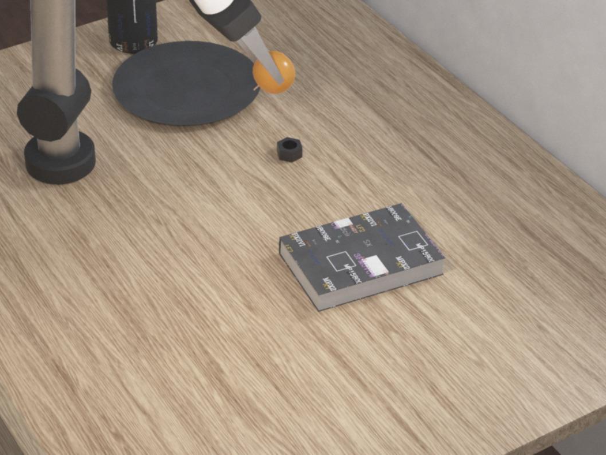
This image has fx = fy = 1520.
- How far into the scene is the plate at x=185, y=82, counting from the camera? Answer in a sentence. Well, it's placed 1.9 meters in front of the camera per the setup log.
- That's 1.9 meters.
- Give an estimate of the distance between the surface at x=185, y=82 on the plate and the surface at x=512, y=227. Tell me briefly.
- Straight line: 0.47 meters.
